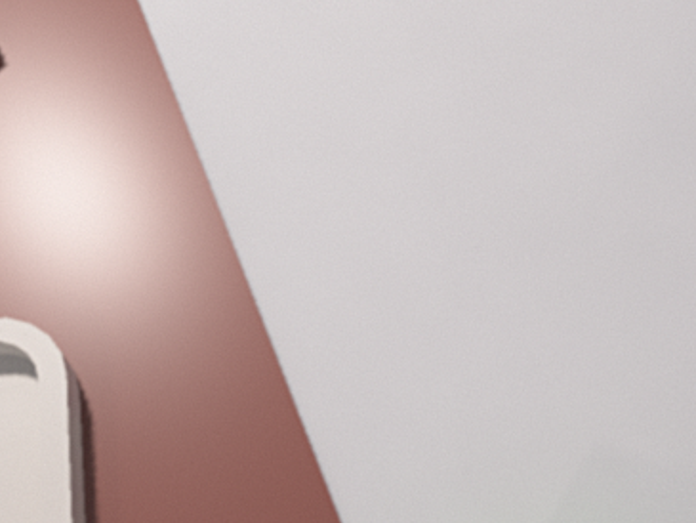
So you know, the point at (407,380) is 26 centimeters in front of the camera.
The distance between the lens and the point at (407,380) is 26 centimeters.
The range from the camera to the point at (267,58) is 34 centimeters.
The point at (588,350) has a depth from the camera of 26 centimeters.
